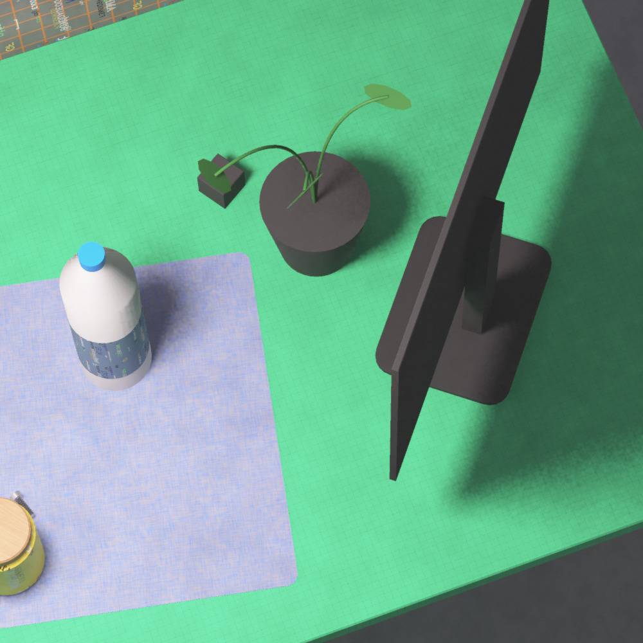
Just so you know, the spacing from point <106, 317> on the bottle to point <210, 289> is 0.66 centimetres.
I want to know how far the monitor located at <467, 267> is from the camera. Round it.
310 centimetres.
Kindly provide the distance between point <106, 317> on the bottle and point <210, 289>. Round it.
0.66 centimetres can't be right. It looks like about 28 centimetres.
